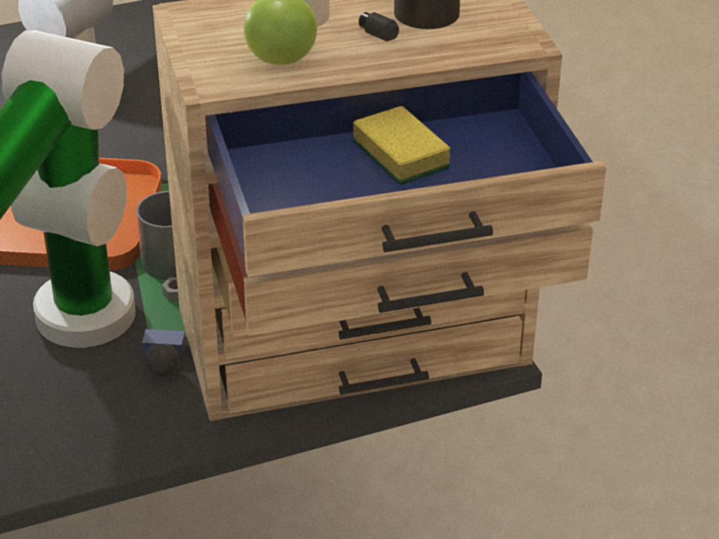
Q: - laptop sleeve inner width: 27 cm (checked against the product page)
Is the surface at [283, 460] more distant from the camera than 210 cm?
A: yep
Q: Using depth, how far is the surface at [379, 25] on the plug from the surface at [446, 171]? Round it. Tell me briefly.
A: Somewhere around 18 cm.
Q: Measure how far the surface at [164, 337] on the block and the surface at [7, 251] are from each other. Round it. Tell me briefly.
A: About 30 cm, straight-line.
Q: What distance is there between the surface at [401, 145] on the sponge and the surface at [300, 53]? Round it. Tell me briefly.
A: approx 15 cm
